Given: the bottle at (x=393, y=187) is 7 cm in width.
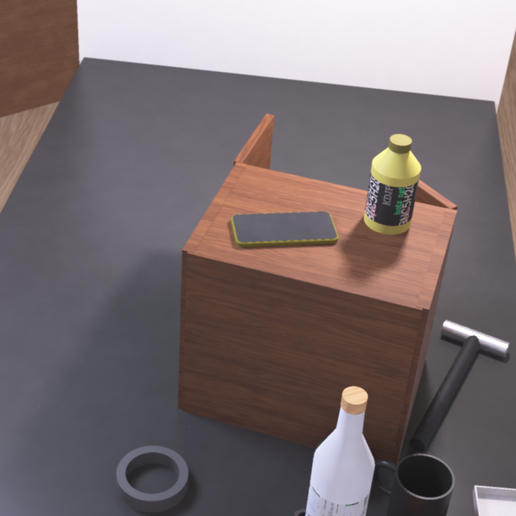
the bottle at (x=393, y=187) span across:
7 cm
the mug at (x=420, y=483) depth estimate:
161 cm
